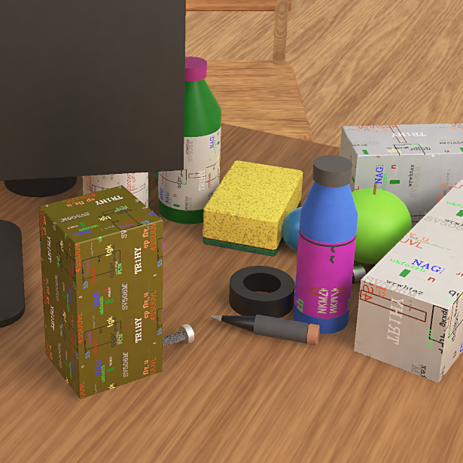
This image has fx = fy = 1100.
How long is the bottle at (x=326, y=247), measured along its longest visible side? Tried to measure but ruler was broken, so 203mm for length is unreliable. Around 149mm
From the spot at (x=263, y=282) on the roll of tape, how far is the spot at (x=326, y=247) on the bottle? Around 103mm
